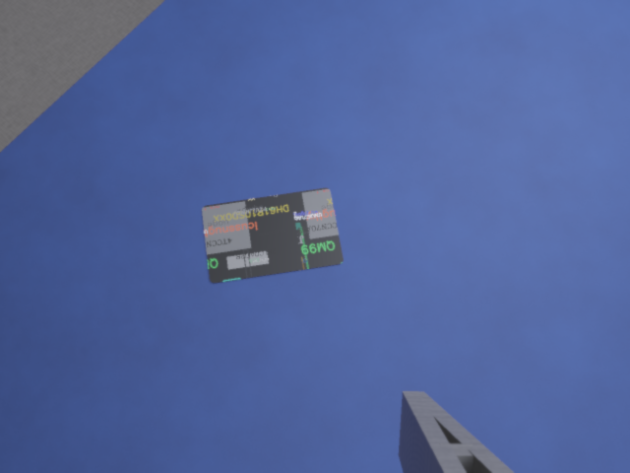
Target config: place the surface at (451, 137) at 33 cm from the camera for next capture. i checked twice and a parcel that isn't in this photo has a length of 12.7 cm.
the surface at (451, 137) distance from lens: 40.6 cm.
